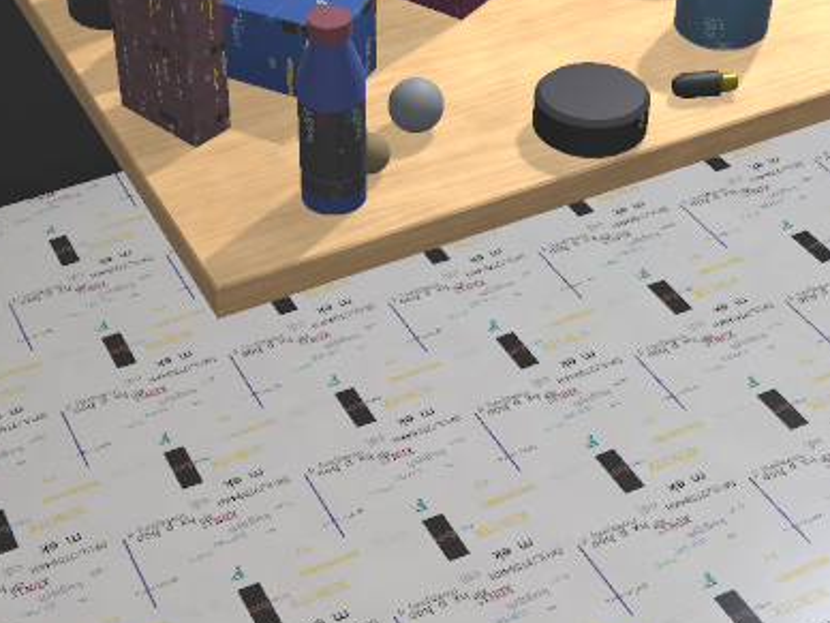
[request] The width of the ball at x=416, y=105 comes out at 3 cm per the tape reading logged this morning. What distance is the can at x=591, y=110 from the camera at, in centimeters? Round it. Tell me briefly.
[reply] Depth: 85 cm.
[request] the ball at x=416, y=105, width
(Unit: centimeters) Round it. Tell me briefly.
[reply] 3 cm wide.
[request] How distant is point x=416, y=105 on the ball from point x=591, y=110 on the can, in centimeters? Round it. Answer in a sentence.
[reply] It comes to 9 cm.
